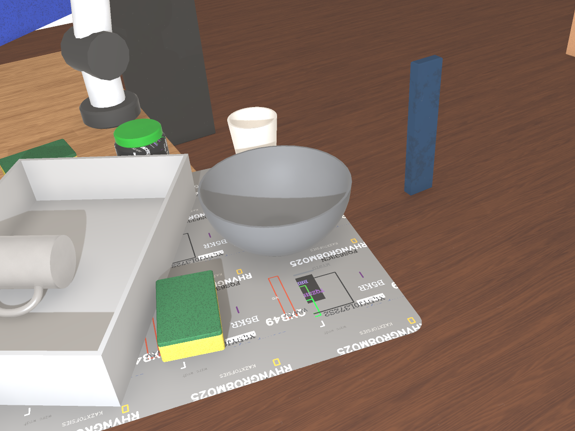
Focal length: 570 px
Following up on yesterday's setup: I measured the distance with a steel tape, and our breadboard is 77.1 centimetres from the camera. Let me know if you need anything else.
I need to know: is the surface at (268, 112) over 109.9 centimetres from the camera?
No.
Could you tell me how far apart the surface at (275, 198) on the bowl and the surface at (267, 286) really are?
Approximately 17 centimetres.
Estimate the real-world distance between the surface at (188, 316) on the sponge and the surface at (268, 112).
Approximately 36.8 centimetres.
